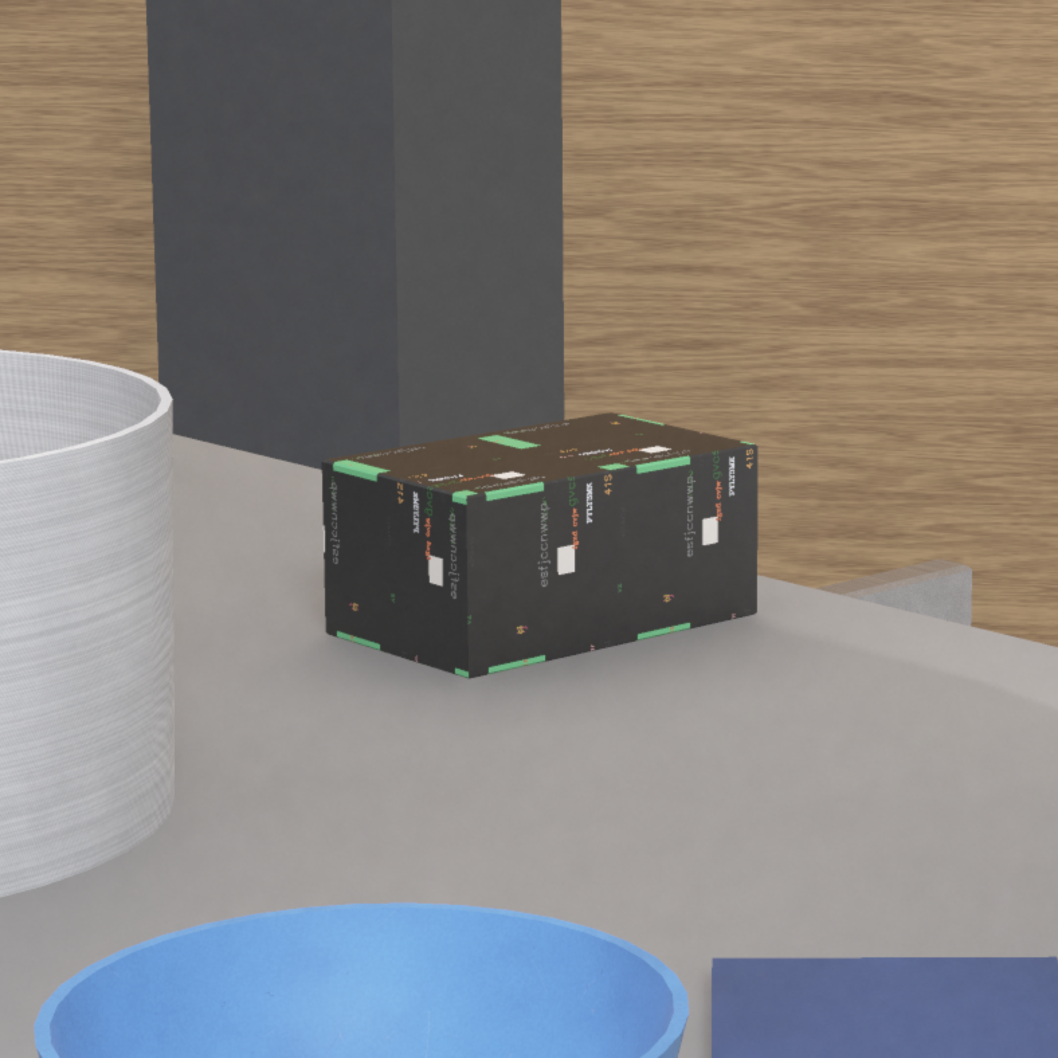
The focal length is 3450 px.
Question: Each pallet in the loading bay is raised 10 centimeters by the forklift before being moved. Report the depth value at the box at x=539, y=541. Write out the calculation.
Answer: True span ≈ 14.8 cm
Edges: (325, 580), (756, 510)
Apparent span = sqrt((756 - 325)^2 + (580 - 510)^2) = 437 px
Depth = focal length * true span / apparent span = 3450 * 14.8 / 437 = 116.8 cm
